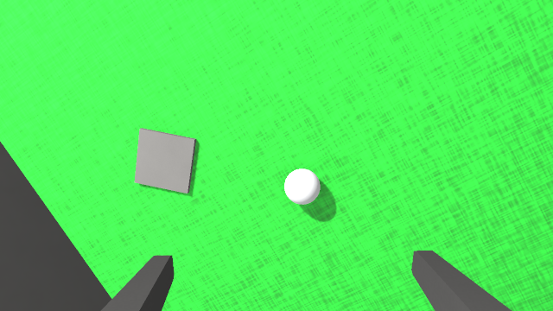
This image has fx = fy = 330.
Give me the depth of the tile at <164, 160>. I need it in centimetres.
26.4 centimeters

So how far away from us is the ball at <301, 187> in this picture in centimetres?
23.4 centimeters

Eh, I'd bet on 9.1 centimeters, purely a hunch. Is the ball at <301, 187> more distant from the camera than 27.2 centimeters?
no

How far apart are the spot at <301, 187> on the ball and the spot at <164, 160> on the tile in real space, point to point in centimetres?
11.4 centimeters

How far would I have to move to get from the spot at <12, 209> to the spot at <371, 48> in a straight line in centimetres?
65.8 centimeters

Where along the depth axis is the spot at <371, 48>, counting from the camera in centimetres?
23.7 centimeters

